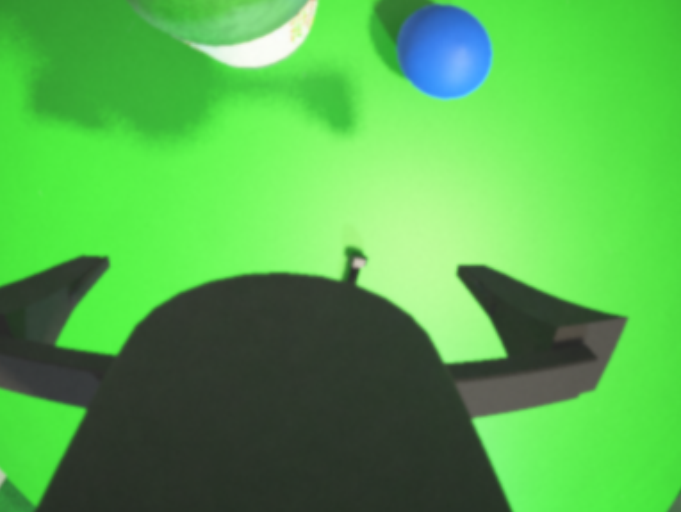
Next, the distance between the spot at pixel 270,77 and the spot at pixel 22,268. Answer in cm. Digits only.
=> 19.1
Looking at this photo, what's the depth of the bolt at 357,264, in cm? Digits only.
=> 20.2
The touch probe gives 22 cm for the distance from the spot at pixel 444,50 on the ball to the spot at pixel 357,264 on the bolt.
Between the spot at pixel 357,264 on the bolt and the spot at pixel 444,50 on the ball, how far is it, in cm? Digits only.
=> 22
